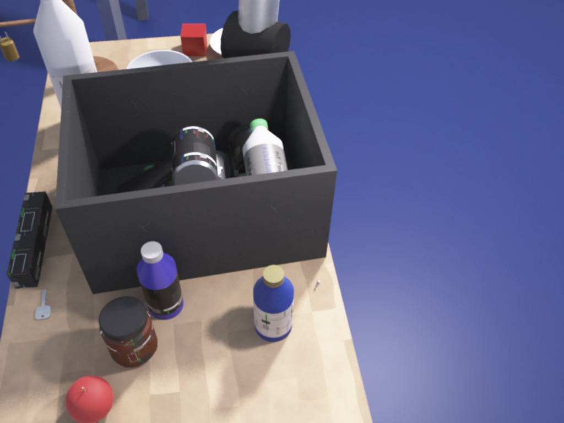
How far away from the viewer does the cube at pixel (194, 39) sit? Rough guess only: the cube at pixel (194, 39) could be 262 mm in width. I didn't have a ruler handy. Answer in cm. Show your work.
Physical span ≈ 6.0 cm
Edge pixels: (180, 40), (206, 40)
Span in pixels = 206 - 180 = 26 px
Focal length ≈ 580 px
Distance from the camera = focal length * physical span / span in pixels = 580 * 6.0 / 26 = 133.8 cm
